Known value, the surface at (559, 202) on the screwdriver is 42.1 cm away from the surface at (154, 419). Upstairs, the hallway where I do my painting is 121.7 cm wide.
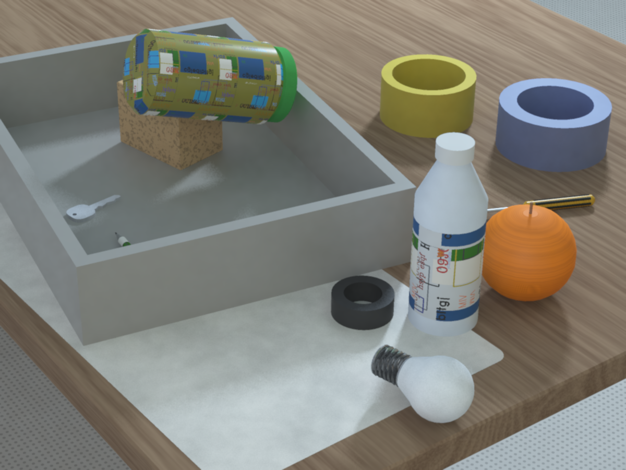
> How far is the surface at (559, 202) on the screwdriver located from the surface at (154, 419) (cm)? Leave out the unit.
42.1
